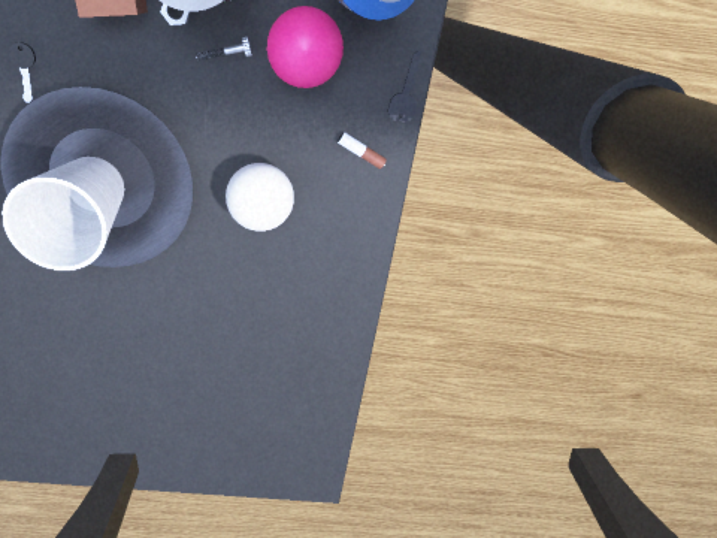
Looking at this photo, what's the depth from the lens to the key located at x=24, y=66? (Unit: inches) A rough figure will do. ~17 in
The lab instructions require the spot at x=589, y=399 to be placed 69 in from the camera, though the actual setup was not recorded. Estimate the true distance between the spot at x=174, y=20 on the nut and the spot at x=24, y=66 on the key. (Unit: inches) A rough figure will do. ~5 in
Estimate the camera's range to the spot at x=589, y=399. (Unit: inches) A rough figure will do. ~67 in
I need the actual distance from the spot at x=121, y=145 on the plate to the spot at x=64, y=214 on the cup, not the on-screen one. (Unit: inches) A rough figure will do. ~3 in
